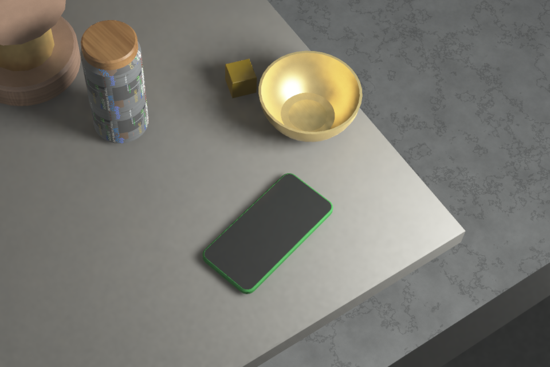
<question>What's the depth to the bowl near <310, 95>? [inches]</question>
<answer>About 47.7 inches</answer>
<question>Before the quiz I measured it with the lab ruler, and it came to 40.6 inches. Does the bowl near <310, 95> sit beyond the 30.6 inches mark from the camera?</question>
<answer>Yes</answer>
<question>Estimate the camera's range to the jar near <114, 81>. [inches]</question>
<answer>About 35.7 inches</answer>
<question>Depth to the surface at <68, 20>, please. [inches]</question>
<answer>About 42.4 inches</answer>
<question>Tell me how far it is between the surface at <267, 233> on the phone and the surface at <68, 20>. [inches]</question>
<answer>About 13.1 inches</answer>
